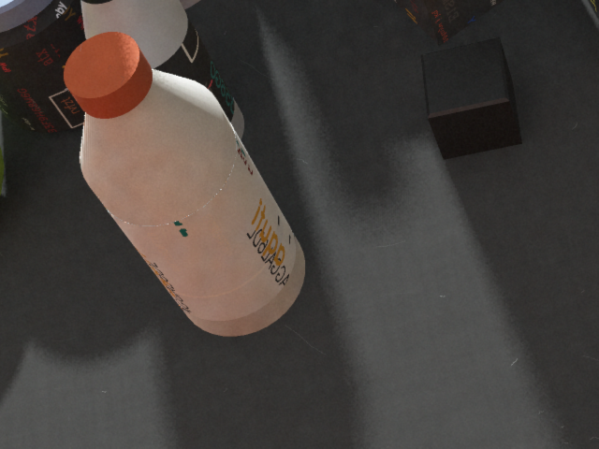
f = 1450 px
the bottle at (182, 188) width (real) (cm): 5.9
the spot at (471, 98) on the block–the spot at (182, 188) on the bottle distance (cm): 14.6
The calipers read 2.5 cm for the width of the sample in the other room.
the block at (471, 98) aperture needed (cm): 3.7
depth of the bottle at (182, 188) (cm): 54.7
